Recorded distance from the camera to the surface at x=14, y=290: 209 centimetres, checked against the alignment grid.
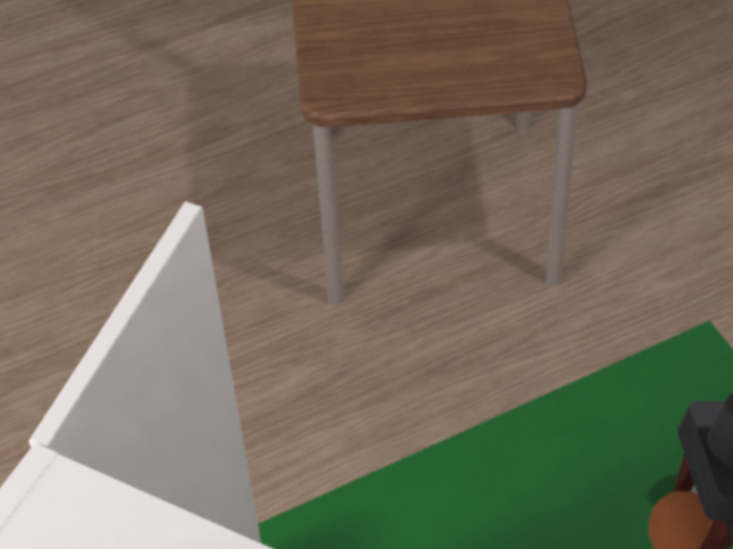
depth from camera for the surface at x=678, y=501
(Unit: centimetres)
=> 100 centimetres.
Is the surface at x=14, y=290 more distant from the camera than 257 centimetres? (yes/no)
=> No.
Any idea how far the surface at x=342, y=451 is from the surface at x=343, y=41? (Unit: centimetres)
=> 47 centimetres
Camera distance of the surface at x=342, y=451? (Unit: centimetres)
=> It's 191 centimetres away.
